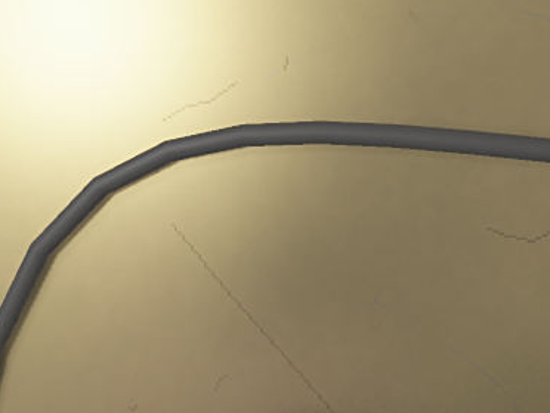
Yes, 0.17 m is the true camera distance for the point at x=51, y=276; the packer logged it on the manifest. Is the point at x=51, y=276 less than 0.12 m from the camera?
no
